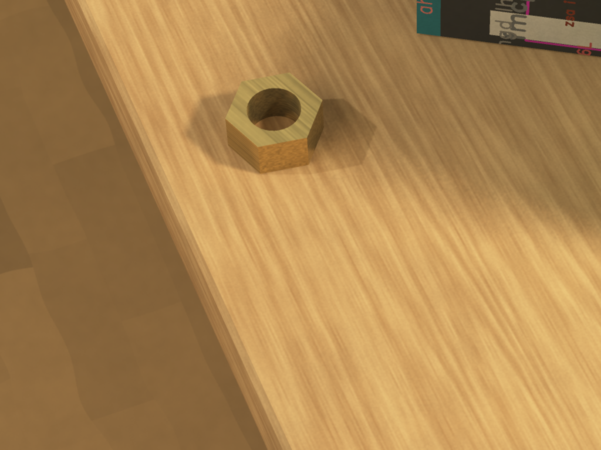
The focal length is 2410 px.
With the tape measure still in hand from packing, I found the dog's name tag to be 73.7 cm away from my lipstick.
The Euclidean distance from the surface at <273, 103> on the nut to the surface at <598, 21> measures 10.1 cm.
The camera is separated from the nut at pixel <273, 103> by 73 cm.
